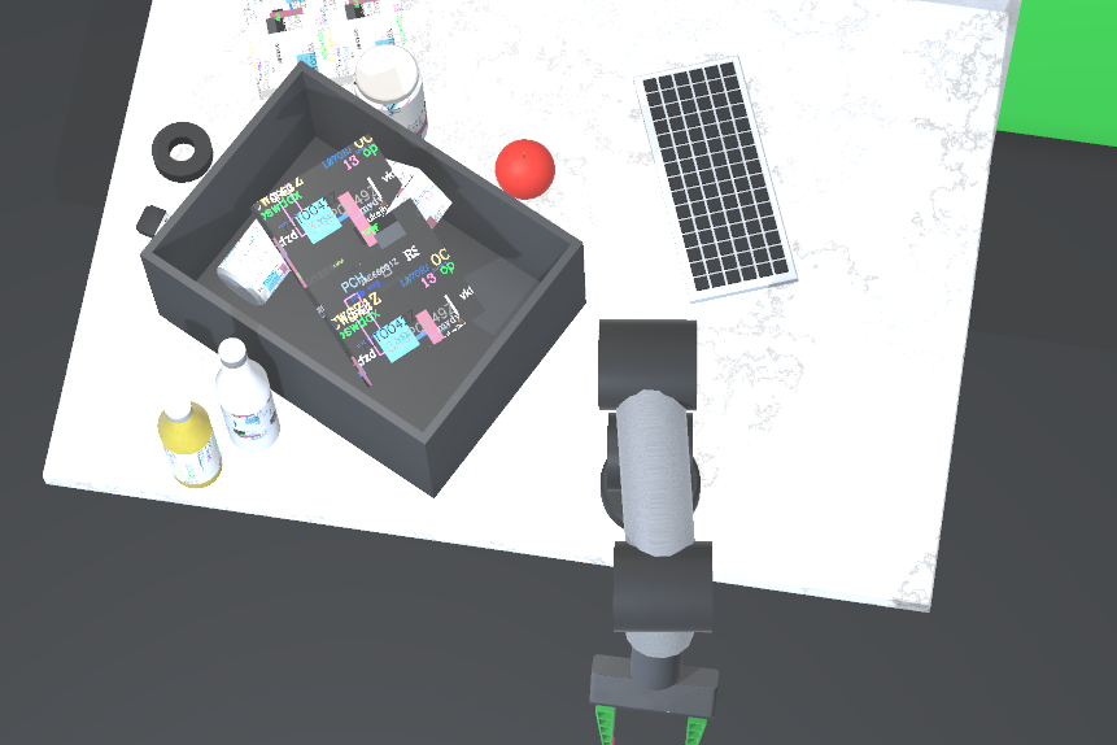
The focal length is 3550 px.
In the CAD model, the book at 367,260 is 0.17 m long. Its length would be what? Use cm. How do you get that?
Physical span = 17.0 cm (given)
So the length is 17.0 cm.
